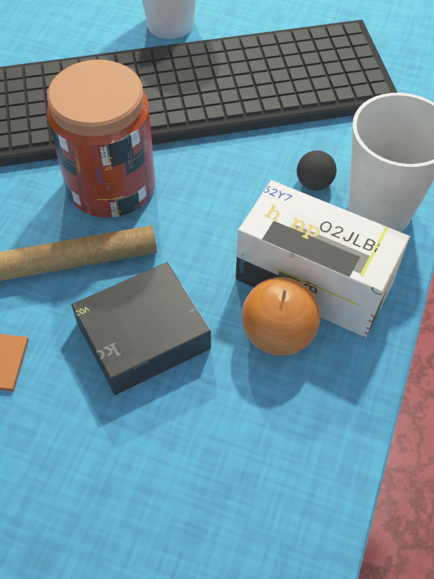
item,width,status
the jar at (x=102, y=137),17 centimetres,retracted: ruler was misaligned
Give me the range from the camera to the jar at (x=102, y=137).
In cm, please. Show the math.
Physical span ≈ 8.1 cm
Edge pixels: (56, 150), (150, 126)
Apparent span = √((150 − 56)² + (150 − 126)²) = 97 px
Focal length ≈ 750 px
Distance from the camera = focal length × physical span / apparent span = 750 × 8.1 / 97 = 62.6 cm
